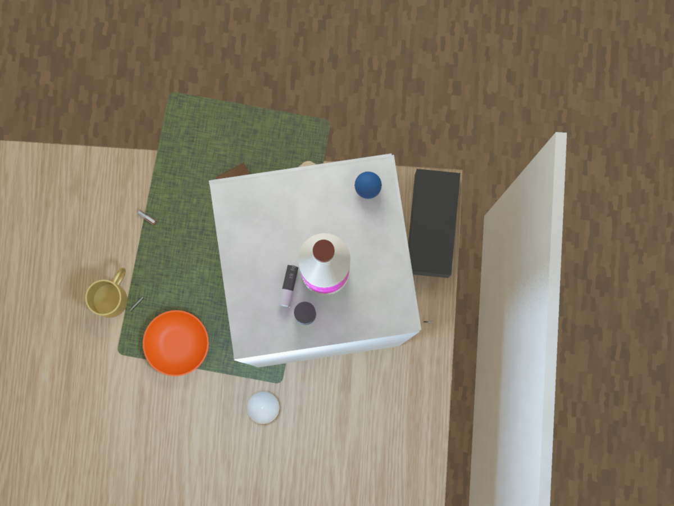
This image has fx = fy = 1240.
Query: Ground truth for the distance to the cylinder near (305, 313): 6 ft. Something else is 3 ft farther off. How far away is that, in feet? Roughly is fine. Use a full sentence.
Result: That would be 9 ft.
